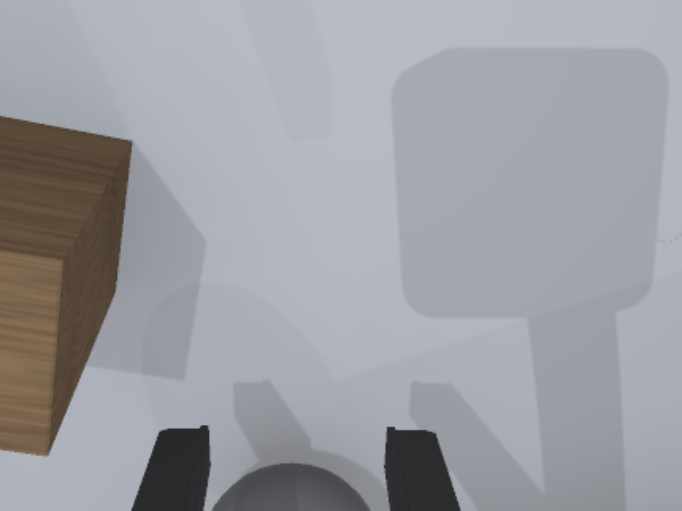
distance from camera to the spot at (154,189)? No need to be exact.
14 centimetres
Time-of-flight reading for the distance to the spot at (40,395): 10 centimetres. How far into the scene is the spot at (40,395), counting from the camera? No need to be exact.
10 centimetres
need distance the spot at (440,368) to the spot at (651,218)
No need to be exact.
5 centimetres
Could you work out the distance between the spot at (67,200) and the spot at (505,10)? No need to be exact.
7 centimetres
